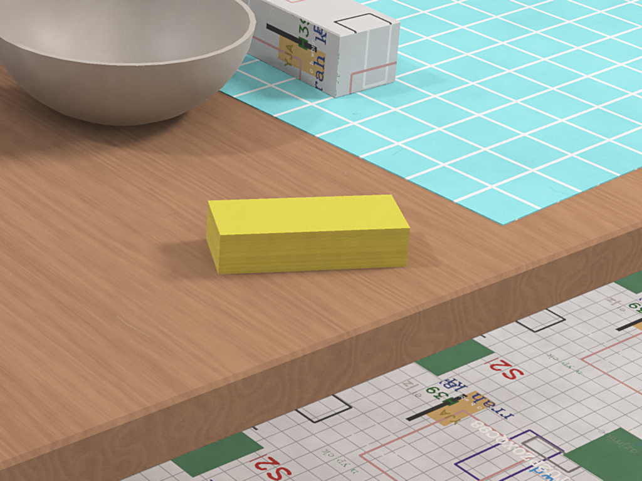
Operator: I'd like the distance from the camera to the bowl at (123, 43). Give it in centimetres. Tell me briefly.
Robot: Estimated at 98.6 cm.
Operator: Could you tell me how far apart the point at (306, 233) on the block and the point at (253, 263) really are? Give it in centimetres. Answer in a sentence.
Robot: It comes to 2.7 cm.
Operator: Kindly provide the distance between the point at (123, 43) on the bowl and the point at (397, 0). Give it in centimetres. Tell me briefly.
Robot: Around 21 cm.
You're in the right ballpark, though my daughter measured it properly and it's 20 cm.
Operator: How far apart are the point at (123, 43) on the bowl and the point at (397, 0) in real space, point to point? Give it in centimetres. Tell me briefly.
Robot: Straight line: 20 cm.
